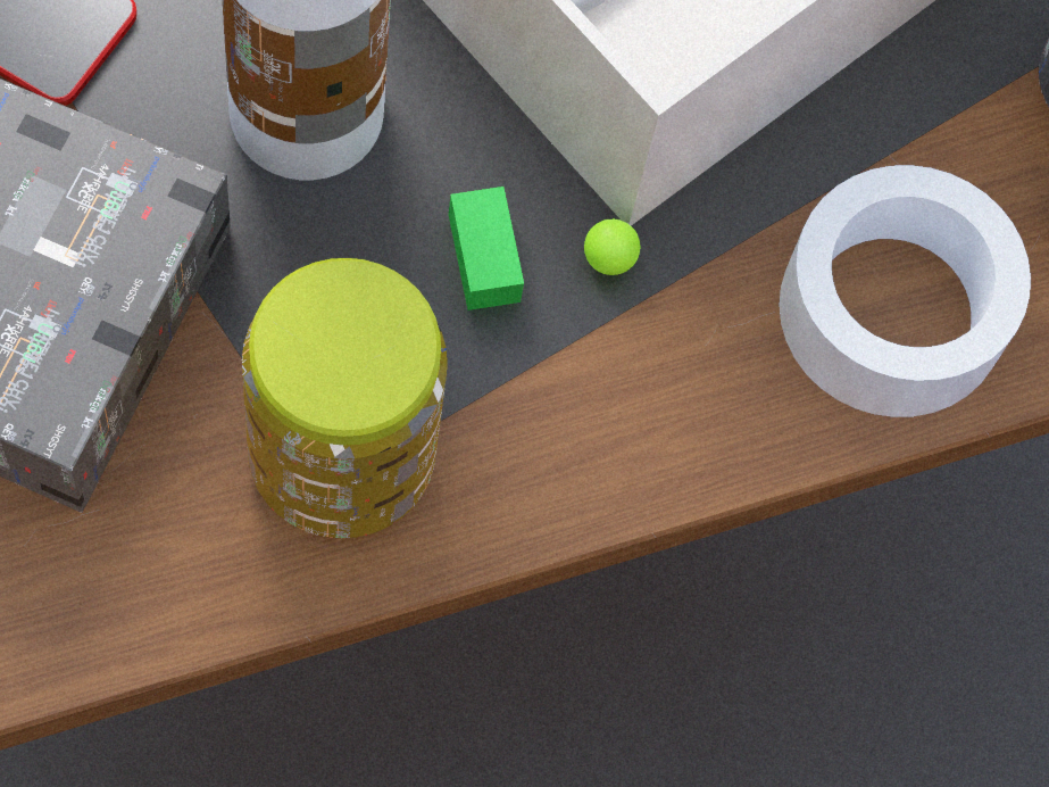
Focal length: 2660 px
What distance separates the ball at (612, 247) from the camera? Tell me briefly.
Estimated at 125.7 centimetres.
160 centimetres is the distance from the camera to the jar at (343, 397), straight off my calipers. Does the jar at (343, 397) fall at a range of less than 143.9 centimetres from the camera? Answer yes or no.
no
